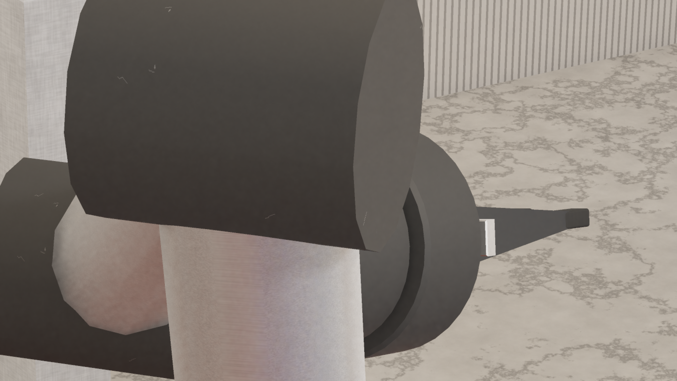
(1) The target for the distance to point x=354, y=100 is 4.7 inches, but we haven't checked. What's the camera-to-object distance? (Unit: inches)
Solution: approximately 22.6 inches
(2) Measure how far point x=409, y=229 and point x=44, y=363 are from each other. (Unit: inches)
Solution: approximately 85.1 inches
